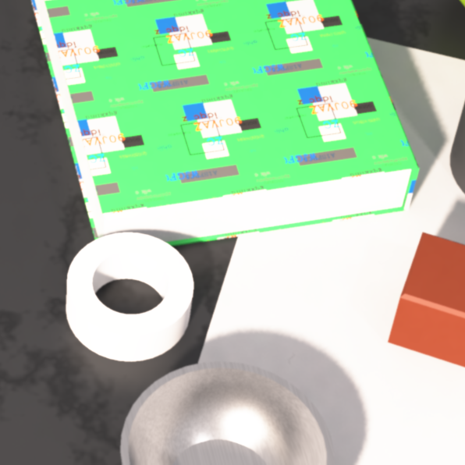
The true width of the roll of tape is 0.051 m.
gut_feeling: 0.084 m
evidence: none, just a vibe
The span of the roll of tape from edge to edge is 0.051 m.
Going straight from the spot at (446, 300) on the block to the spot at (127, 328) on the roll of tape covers 0.129 m.
